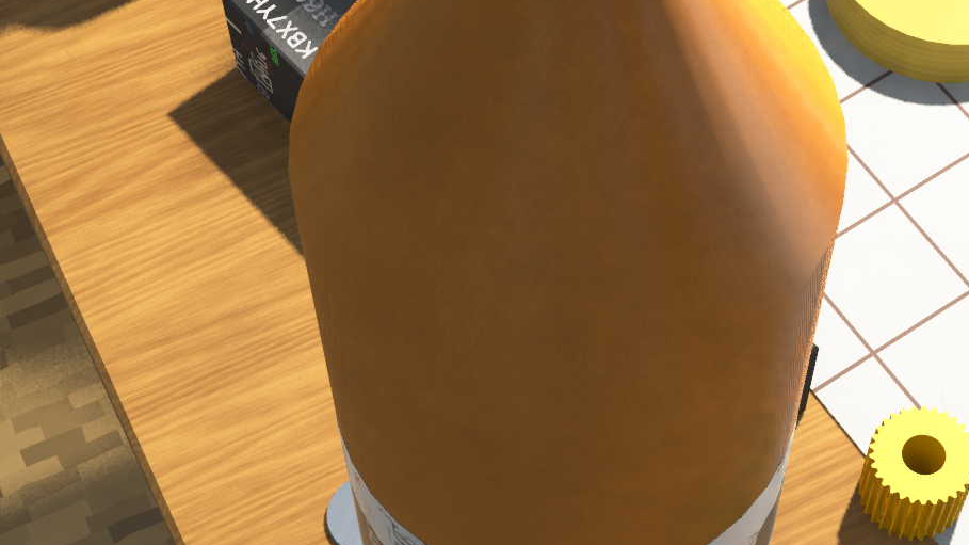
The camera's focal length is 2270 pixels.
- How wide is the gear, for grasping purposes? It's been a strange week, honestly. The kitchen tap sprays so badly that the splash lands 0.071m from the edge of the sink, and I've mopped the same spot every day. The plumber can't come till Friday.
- I'd say 0.026m.
